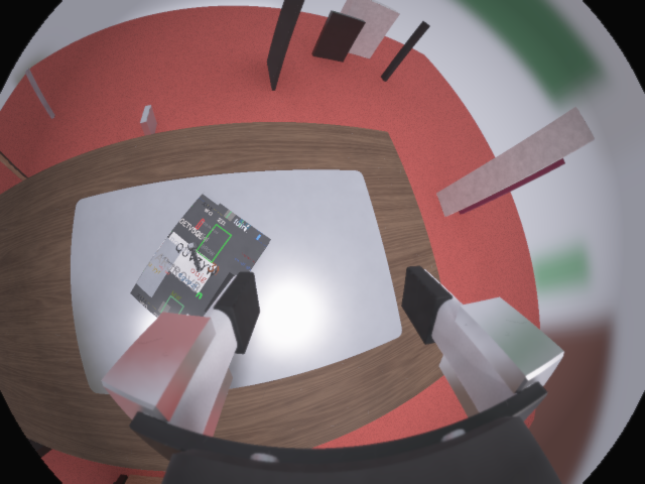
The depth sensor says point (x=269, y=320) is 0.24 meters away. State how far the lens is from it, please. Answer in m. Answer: 0.24 m
